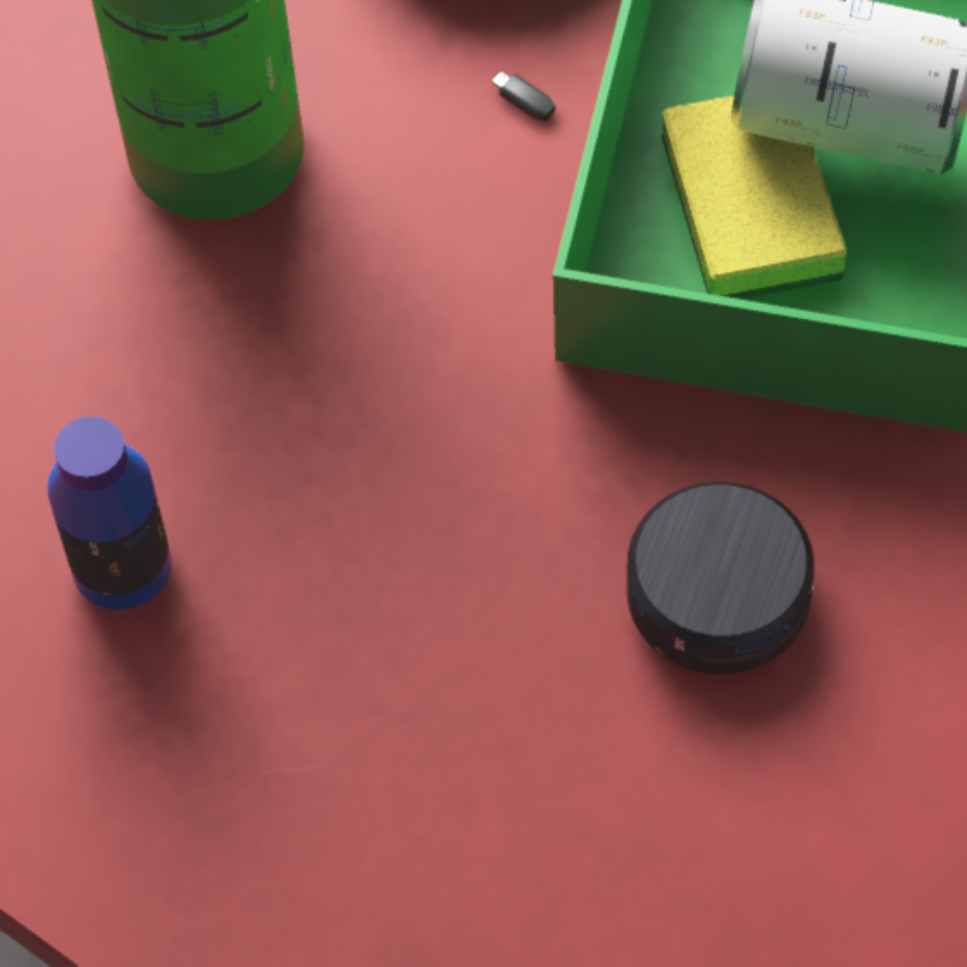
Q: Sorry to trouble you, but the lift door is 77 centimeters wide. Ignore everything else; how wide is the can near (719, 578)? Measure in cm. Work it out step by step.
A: Depth ≈ 144.1 cm
Opposite edges: (628, 572), (812, 583)
Size in pixels = √((812 - 628)² + (583 - 572)²) = 184 px
Focal length ≈ 3200 px
True size = depth × size in pixels / focal length = 144.1 × 184 / 3200 = 8.3 cm
